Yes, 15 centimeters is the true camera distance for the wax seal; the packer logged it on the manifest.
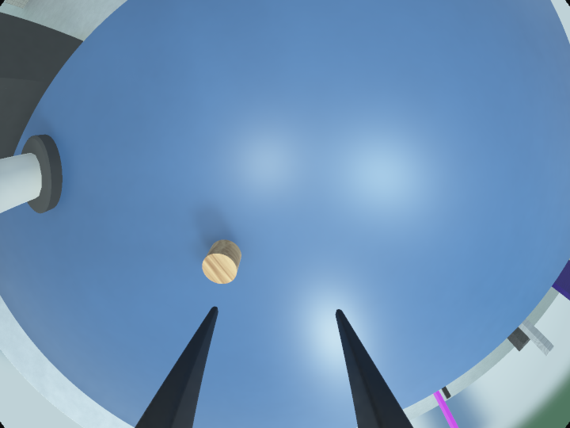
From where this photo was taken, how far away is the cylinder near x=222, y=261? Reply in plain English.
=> Along the camera's viewing axis, the cylinder near x=222, y=261 is 15.2 centimeters out.
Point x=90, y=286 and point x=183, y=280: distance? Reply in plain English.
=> Measured point to point, point x=90, y=286 and point x=183, y=280 are 15 centimeters apart.
